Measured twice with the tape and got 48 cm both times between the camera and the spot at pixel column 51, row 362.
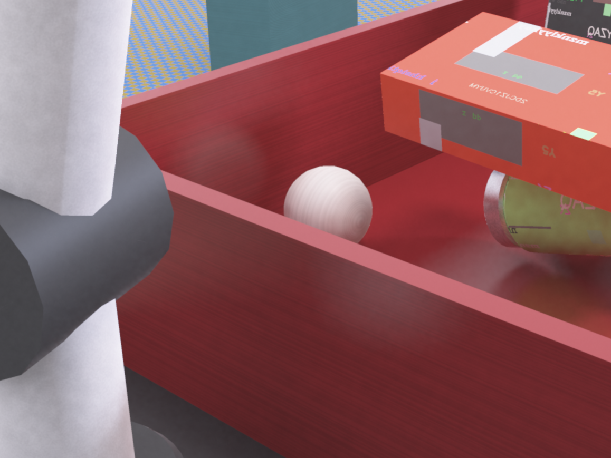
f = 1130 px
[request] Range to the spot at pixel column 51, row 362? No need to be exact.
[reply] 48 cm
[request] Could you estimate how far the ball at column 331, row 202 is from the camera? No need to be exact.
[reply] 80 cm
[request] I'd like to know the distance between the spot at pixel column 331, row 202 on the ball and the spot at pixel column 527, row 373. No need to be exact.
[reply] 35 cm
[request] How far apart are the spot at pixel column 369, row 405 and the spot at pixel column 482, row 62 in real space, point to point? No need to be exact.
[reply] 29 cm
